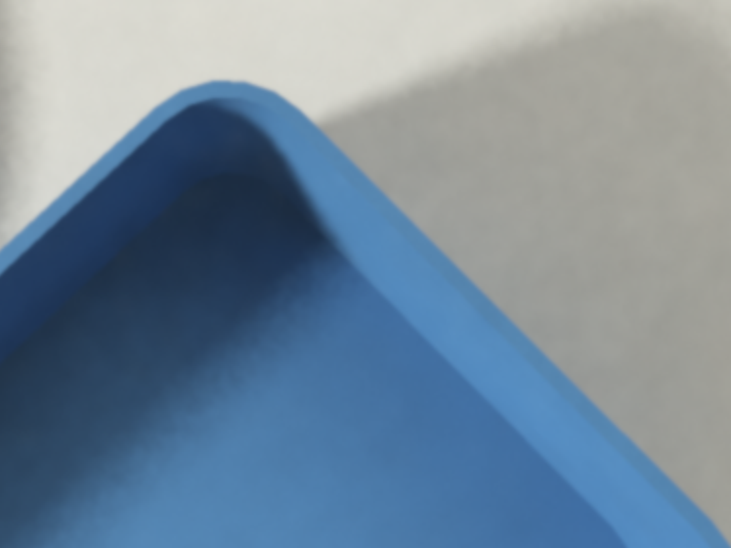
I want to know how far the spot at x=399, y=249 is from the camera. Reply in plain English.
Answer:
The camera sees the spot at x=399, y=249 at a depth of 24.4 cm.
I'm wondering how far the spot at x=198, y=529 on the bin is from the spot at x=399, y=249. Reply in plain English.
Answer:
The 3D distance between the spot at x=198, y=529 on the bin and the spot at x=399, y=249 comes to 8.4 cm.
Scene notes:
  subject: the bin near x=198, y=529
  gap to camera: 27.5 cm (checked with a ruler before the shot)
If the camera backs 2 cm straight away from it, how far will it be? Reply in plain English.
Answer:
It works out to 29.5 cm.
